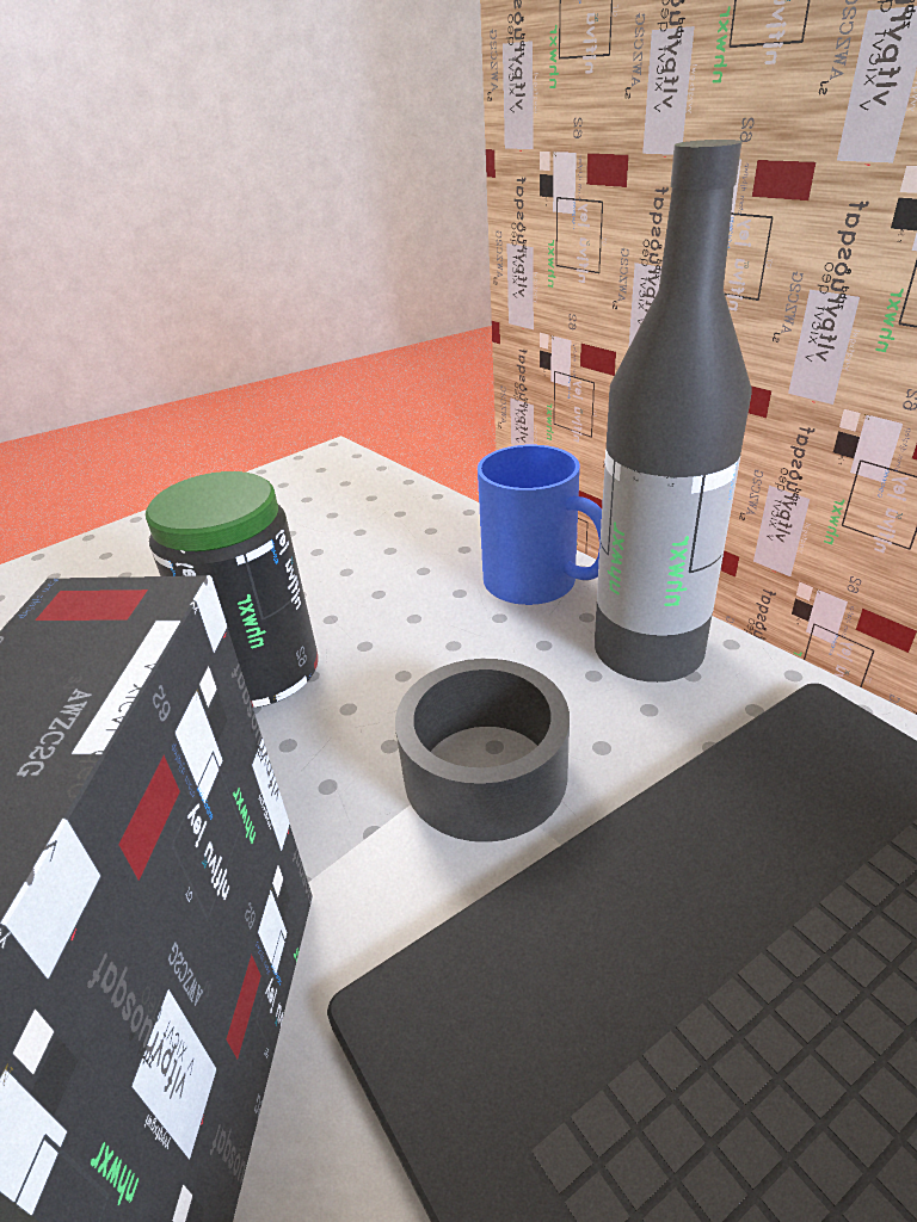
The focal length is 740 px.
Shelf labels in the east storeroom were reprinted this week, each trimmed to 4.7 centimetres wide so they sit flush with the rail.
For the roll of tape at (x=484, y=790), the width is 8.9 centimetres.
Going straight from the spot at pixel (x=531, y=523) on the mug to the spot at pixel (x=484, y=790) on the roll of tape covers 21.9 centimetres.
